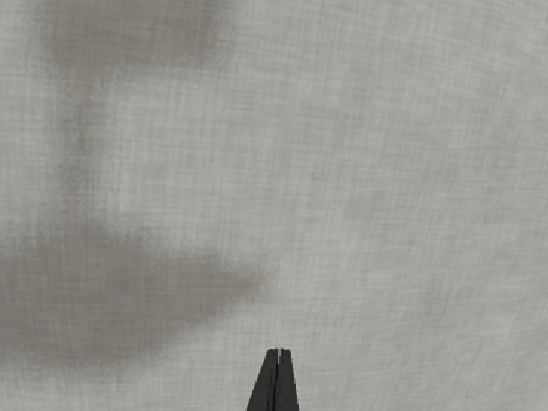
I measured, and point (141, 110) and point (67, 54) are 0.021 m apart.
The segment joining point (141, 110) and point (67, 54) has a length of 0.021 m.
